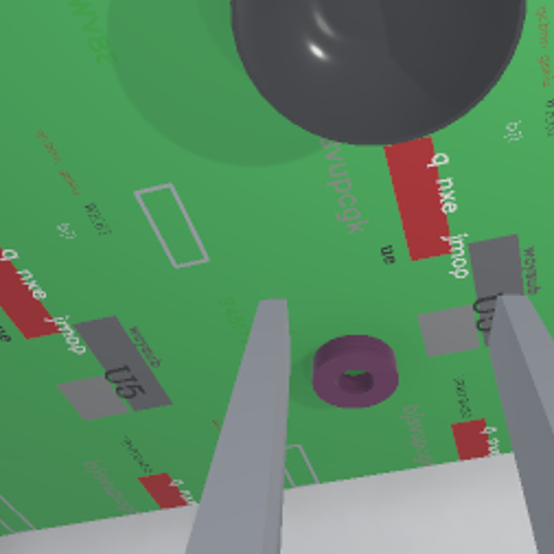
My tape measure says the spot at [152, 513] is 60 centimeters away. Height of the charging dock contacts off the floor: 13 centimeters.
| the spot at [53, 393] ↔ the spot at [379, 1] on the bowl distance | 35.5 centimeters |
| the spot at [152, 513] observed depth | 60 centimeters |
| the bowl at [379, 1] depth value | 24.8 centimeters |
